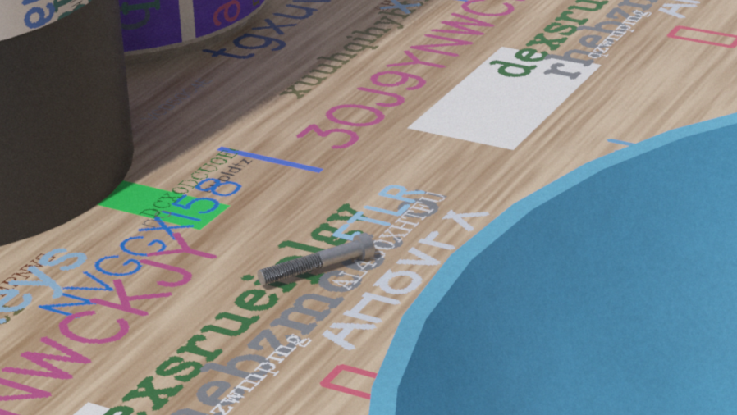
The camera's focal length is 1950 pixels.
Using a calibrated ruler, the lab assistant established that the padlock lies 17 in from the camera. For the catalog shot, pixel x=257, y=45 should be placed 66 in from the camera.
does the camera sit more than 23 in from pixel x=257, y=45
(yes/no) no
